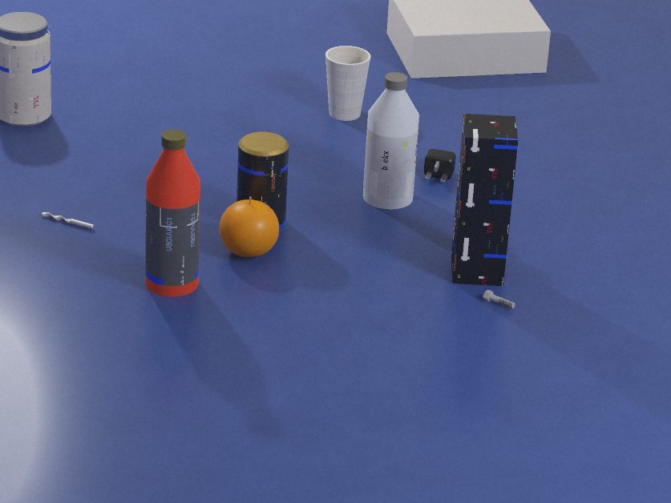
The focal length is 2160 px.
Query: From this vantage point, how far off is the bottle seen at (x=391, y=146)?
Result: 9.5 feet
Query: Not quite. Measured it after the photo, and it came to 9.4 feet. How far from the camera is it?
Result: 9.4 feet
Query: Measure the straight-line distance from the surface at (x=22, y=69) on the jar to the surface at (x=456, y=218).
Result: 2.3 feet
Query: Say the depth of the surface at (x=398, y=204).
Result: 9.6 feet
